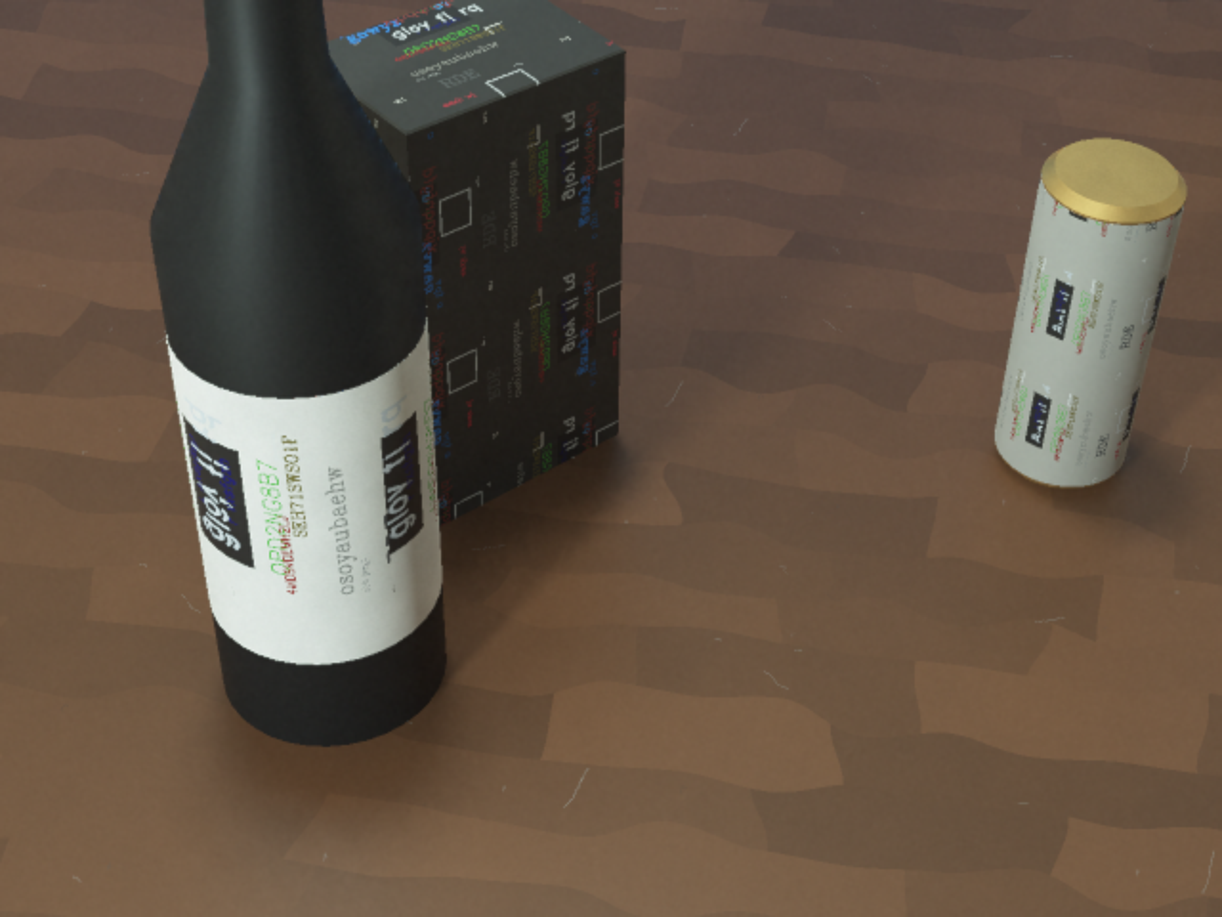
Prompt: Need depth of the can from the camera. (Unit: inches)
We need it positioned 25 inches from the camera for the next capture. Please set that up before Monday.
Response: About 29 inches

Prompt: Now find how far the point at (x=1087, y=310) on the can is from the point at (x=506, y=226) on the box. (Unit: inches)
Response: About 8 inches

